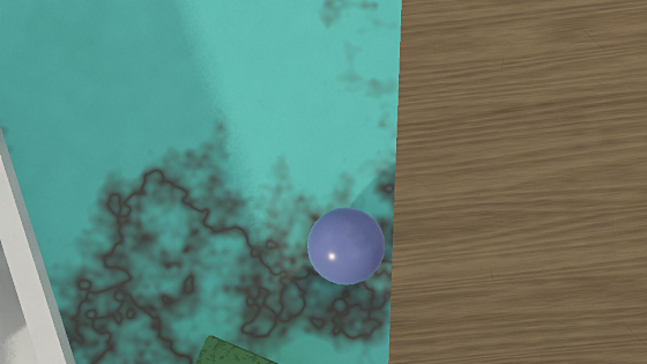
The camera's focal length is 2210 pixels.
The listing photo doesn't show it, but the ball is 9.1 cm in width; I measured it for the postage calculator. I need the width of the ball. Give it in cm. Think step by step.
Real size ≈ 9.1 cm (from the question)
So the width is 9.1 cm.
